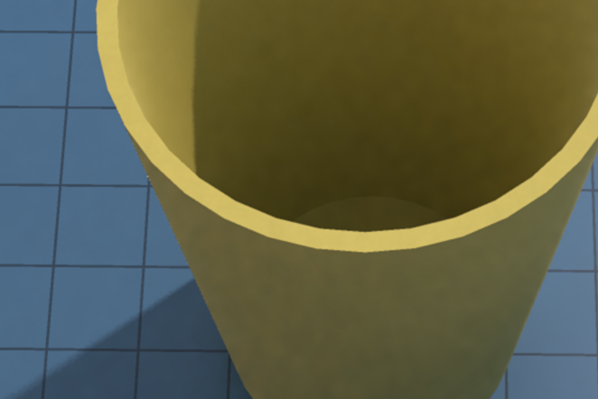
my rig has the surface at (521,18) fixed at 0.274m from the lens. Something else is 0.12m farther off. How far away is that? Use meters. 0.394m
